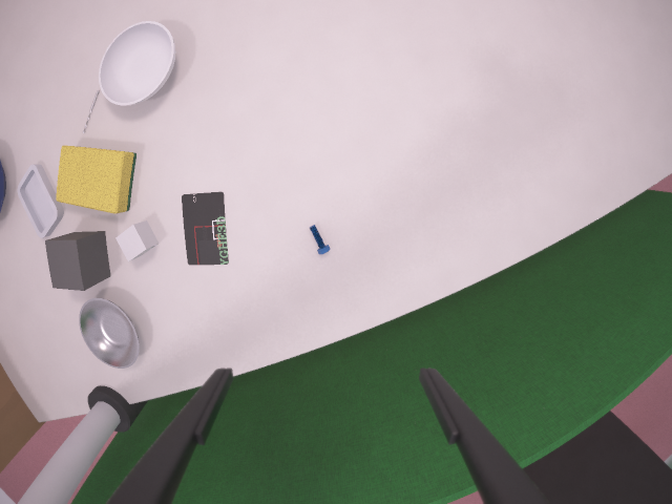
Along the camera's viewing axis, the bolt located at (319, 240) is 14 inches out.
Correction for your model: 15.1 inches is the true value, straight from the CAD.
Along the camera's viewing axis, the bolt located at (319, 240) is 15.1 inches out.
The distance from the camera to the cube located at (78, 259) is 12.4 inches.
